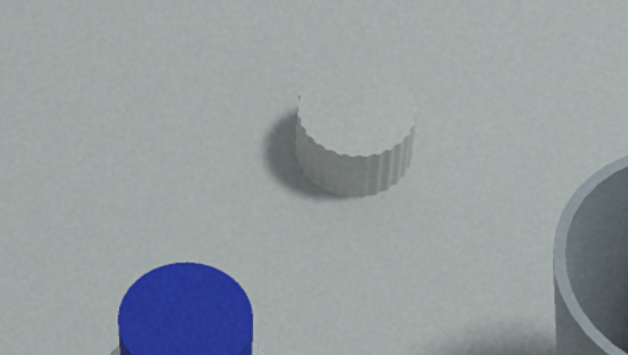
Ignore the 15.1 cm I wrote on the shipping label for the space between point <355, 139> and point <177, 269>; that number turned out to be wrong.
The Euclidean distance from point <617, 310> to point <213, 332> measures 16.7 cm.
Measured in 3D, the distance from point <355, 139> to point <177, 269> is 16.6 cm.
